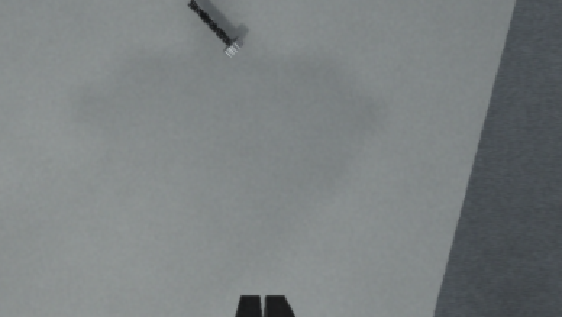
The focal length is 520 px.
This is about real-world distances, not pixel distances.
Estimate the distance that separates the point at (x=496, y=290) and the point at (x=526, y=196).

11.7 inches

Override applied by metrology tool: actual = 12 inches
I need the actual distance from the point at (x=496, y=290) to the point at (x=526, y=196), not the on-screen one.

12 inches

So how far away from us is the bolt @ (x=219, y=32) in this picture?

13.6 inches

